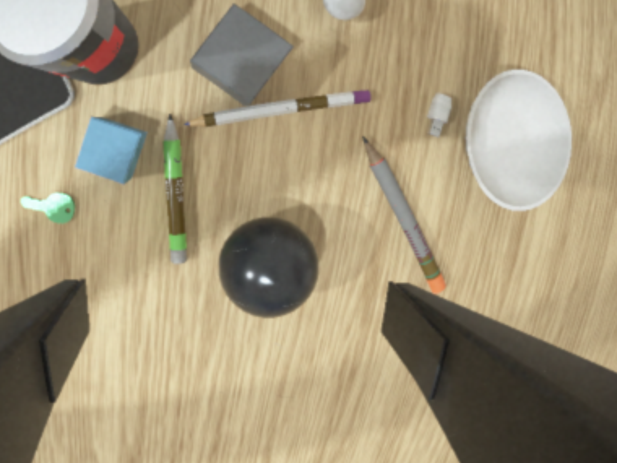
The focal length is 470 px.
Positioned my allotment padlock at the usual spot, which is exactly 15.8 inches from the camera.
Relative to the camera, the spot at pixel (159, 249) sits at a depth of 12.7 inches.
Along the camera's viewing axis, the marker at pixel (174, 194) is 12 inches out.
